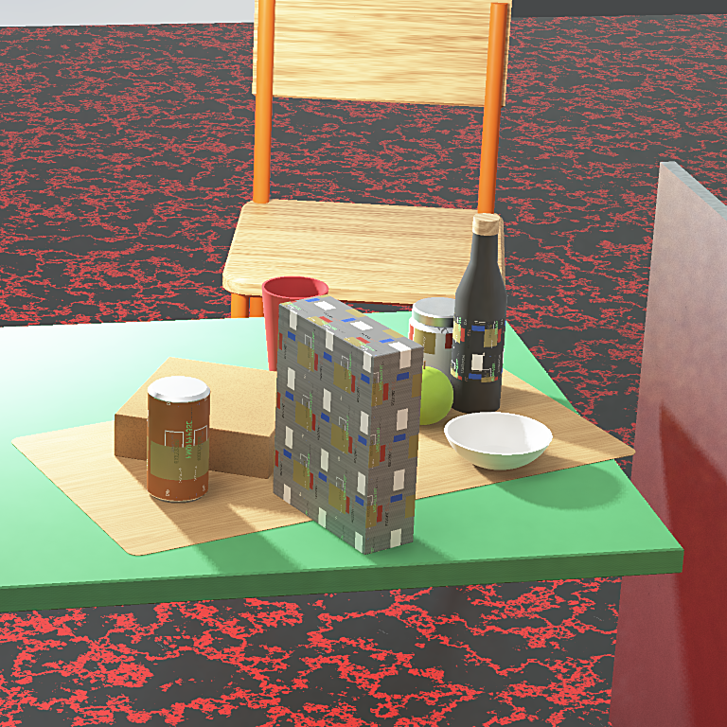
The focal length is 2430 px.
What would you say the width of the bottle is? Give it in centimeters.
6 cm
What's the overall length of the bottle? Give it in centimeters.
23 cm
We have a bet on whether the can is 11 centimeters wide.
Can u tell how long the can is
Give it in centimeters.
13 cm
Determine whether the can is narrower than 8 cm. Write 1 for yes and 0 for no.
1
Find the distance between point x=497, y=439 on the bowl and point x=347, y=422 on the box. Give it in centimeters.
34 cm
